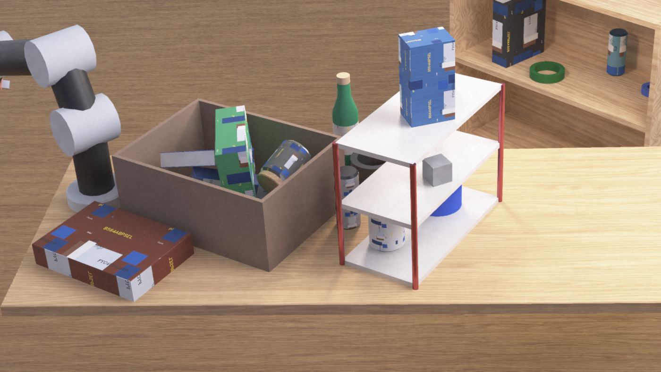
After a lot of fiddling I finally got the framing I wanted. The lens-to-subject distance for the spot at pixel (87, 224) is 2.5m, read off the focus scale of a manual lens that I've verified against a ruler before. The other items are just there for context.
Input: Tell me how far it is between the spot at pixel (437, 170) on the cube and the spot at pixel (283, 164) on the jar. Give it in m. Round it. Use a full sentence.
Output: The distance from the spot at pixel (437, 170) on the cube to the spot at pixel (283, 164) on the jar is 0.3m.
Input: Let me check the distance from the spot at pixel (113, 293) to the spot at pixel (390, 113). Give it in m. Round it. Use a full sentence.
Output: From the spot at pixel (113, 293) to the spot at pixel (390, 113) it is 0.7m.
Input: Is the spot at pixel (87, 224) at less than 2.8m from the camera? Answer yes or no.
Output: Yes
